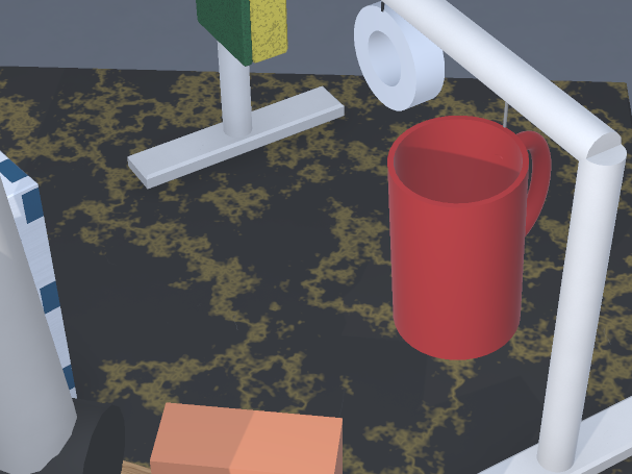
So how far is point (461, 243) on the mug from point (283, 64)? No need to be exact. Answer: Estimated: 199 centimeters.
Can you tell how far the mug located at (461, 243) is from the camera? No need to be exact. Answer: Depth: 69 centimeters.
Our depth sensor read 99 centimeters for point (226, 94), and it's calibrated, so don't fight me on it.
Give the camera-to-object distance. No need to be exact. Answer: You said it's 99 centimeters.
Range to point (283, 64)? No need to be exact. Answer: The camera is 265 centimeters from point (283, 64).
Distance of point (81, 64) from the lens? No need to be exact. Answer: Depth: 266 centimeters.
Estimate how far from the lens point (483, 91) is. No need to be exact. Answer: The depth is 107 centimeters.
